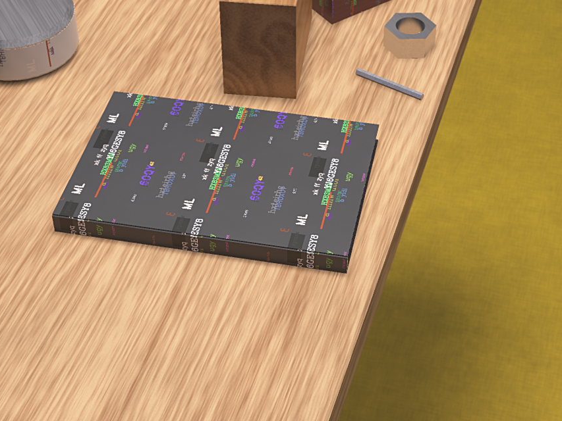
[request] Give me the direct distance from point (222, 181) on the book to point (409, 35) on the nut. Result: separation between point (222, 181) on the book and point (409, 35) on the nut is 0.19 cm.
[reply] 0.19 cm can't be right. It looks like about 0.193 meters.
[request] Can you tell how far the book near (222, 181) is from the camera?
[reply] I'd estimate 0.75 meters.
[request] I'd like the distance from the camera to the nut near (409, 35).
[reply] About 0.854 meters.
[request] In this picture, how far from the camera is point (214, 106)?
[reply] Depth: 0.804 meters.
